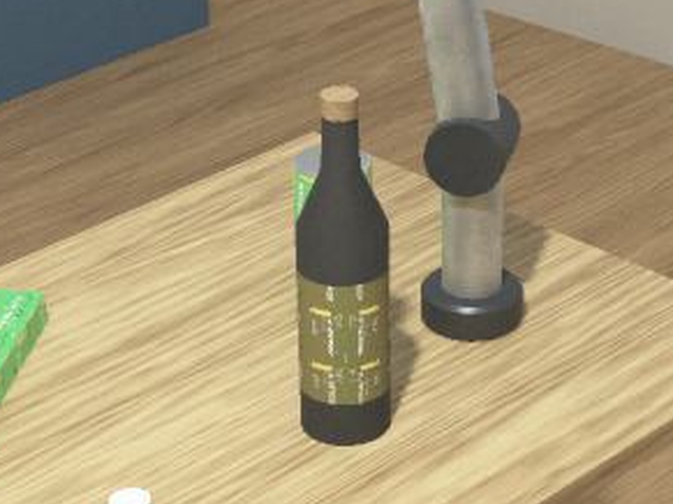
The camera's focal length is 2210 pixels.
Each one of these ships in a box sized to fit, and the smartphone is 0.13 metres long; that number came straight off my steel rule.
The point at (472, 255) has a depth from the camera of 2 metres.
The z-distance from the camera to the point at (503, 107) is 1.9 metres.
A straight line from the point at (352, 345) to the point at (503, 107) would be 0.3 metres long.
